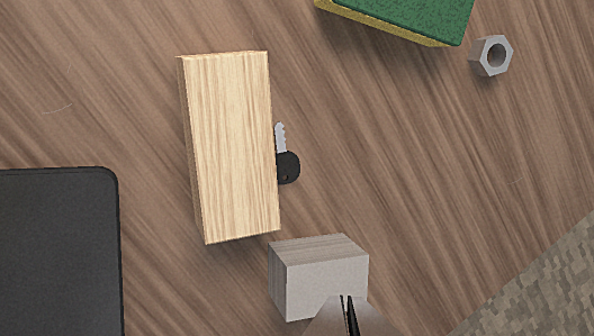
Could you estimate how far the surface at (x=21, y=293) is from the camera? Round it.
27cm

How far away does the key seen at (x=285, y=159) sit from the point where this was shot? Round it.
31cm

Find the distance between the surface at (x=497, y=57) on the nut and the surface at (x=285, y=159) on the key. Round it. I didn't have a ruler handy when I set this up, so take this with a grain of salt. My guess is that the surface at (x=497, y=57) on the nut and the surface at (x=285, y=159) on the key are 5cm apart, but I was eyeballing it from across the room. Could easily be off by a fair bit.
17cm

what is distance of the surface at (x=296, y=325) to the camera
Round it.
35cm

